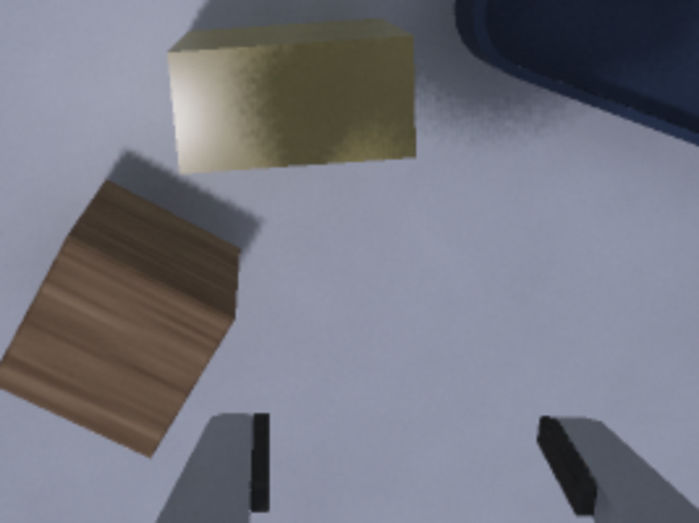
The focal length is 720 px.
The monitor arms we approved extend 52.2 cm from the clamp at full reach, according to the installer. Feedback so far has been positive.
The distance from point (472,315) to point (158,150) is 11.6 cm.
